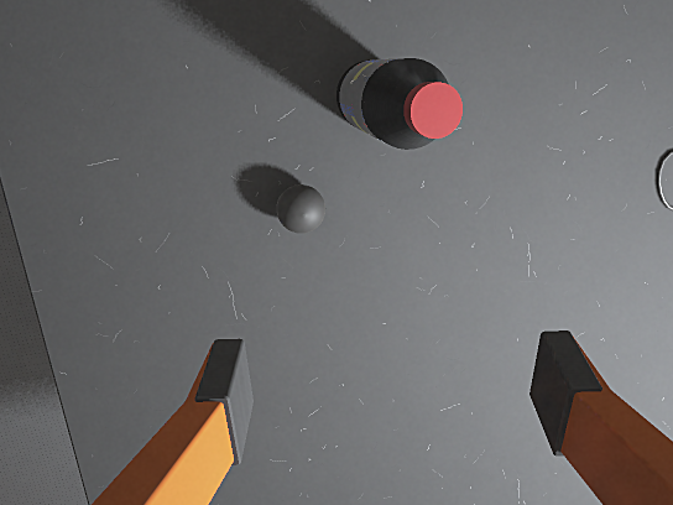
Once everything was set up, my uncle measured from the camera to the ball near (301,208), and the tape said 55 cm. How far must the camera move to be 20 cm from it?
35 cm.

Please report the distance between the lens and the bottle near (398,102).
Approximately 40.1 cm.

